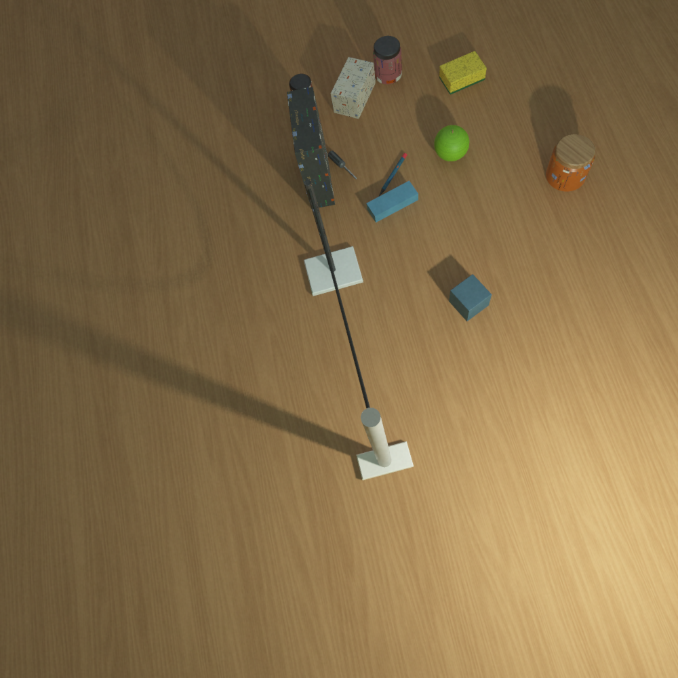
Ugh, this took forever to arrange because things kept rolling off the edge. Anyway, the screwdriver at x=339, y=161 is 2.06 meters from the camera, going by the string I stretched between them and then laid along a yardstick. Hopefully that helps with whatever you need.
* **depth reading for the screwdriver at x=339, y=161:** 2.06 meters
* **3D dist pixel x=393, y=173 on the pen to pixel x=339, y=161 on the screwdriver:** 0.19 meters
